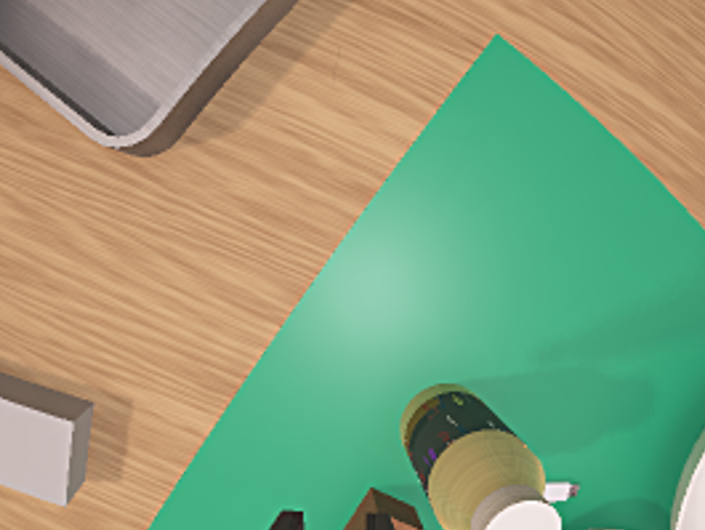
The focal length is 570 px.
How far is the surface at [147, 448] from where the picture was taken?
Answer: Roughly 10.6 inches
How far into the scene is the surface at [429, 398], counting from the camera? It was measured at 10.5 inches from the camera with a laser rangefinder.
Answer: 10.5 inches
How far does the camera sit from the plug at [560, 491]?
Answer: Roughly 11.3 inches
